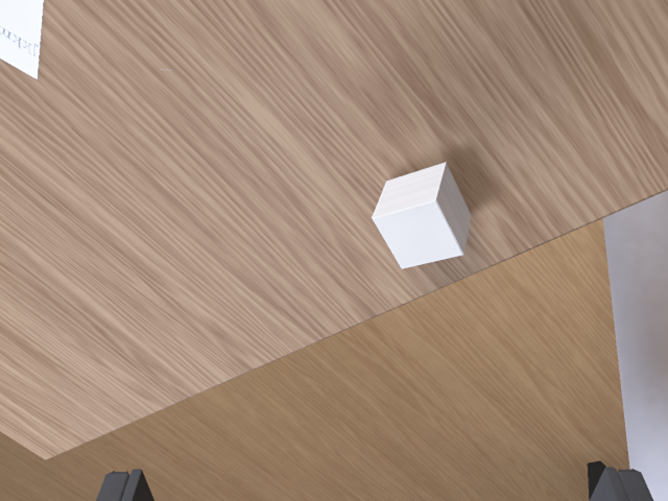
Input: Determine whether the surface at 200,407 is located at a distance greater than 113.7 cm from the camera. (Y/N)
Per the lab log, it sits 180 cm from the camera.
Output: Y
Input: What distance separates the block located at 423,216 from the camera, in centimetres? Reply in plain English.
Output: The camera is 13.1 cm from the block located at 423,216.
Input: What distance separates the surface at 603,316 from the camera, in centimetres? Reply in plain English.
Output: That's 110.4 cm.
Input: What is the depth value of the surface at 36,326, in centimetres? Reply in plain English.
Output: 25 cm from the camera.
